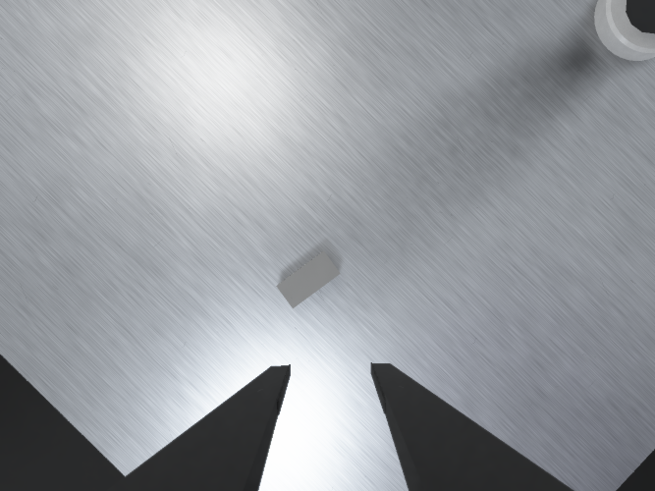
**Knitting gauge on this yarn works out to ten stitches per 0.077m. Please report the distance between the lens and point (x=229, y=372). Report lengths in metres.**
0.413m.

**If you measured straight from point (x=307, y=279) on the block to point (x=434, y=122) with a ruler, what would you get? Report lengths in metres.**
0.21m.

